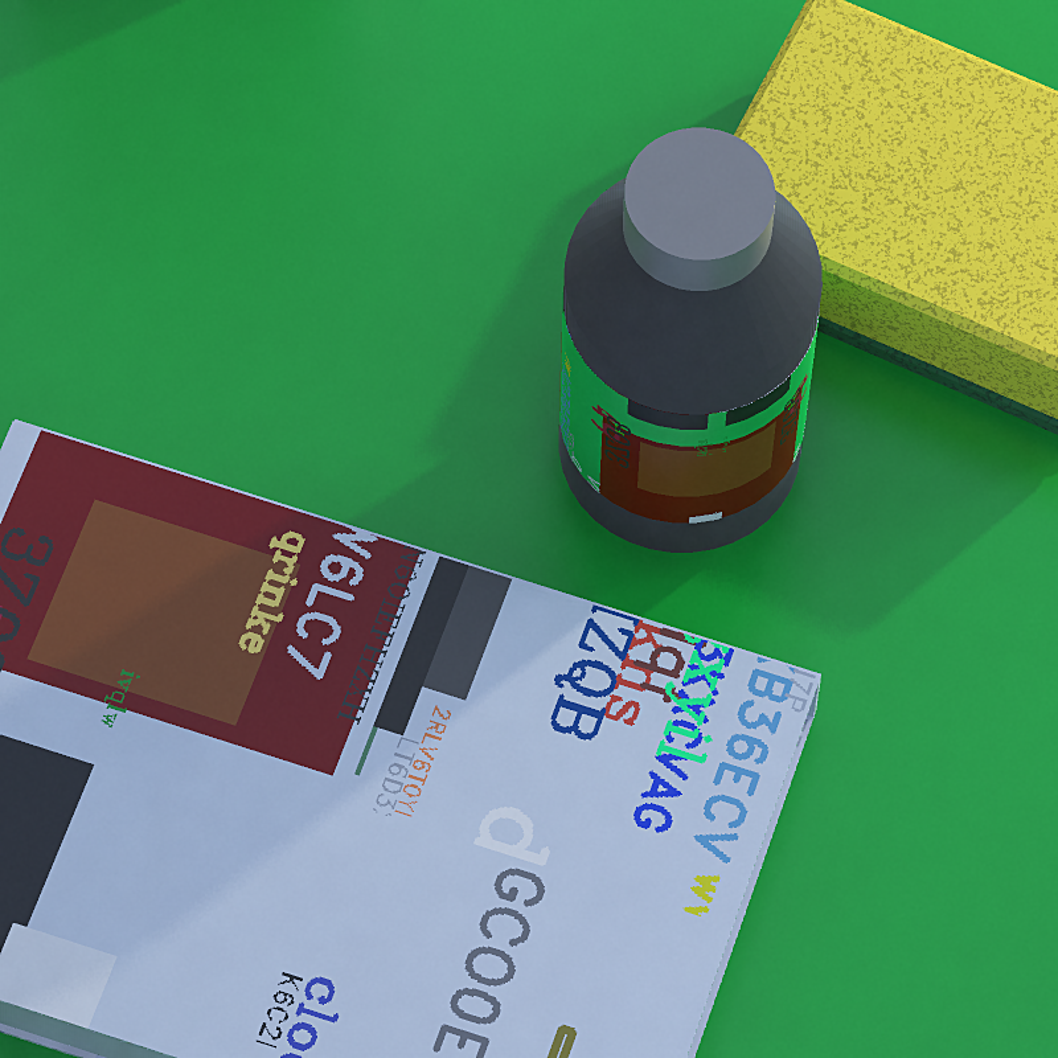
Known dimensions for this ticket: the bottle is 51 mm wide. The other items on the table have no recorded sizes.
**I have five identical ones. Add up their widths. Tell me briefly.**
That would be 255 mm.

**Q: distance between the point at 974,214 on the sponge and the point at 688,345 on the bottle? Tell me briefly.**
It comes to 104 mm.

